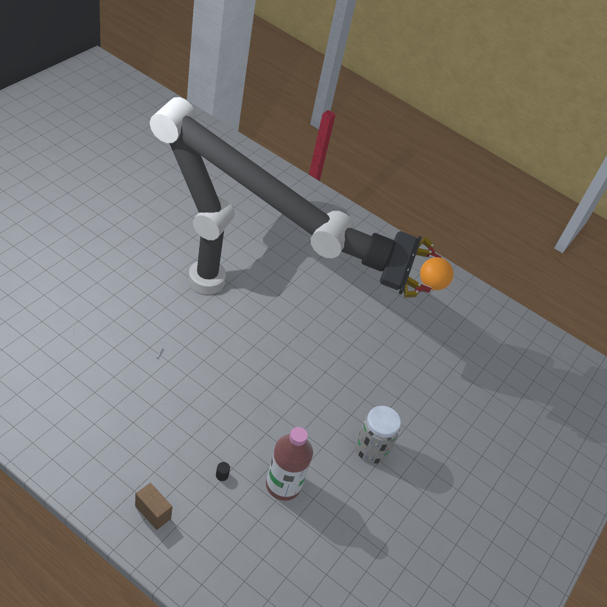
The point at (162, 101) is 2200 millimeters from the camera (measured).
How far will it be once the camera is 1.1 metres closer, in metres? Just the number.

1.1

